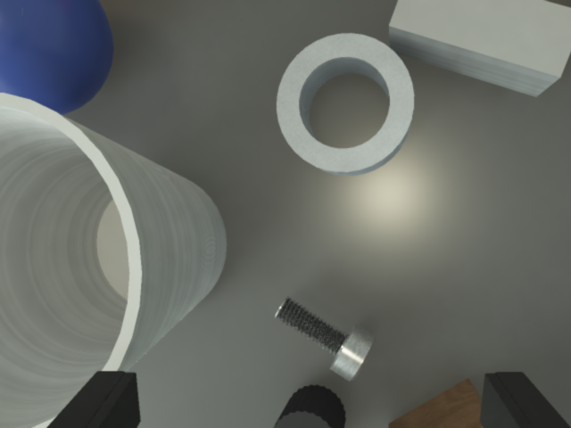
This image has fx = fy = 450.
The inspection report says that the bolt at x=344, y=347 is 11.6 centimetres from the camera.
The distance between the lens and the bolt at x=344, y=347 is 11.6 centimetres.
